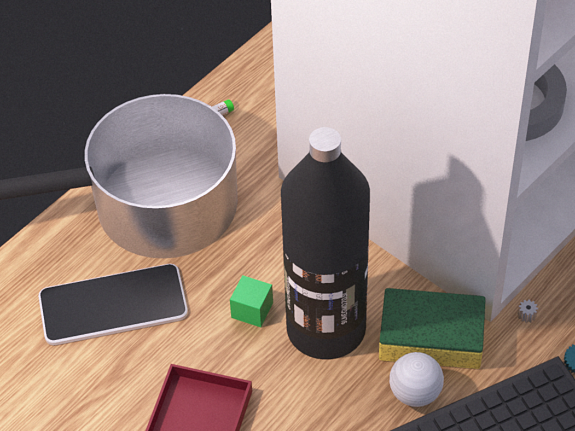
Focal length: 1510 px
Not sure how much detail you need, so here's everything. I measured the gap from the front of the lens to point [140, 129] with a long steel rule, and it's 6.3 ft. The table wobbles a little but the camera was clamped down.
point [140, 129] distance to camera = 6.3 ft.
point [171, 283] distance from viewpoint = 6 ft.
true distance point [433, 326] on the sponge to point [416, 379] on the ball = 0.3 ft.
